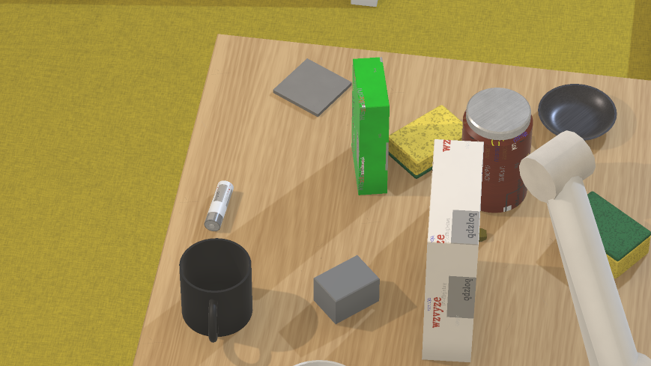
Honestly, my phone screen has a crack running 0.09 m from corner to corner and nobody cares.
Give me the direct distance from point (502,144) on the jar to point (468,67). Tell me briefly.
~0.3 m
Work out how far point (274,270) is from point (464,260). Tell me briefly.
Close to 0.33 m.
